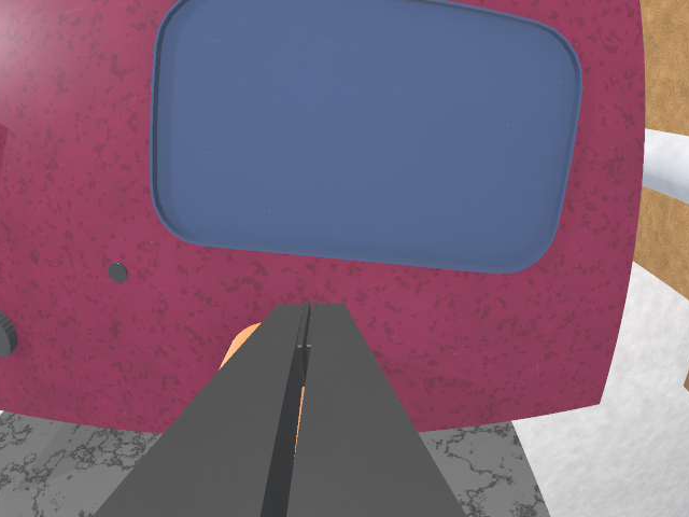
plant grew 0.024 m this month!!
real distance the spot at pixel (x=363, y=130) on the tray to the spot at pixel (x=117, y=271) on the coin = 0.22 m
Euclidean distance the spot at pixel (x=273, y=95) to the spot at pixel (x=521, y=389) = 0.31 m
